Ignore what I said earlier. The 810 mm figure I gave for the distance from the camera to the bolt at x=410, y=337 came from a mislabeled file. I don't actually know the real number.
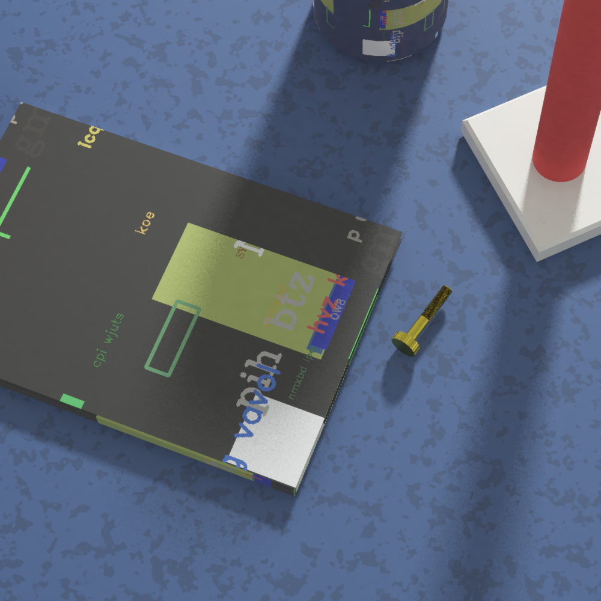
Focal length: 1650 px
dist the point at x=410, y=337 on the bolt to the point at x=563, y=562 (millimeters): 133
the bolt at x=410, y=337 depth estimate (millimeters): 821
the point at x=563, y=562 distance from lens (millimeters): 785
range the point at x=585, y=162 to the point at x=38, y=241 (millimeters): 286
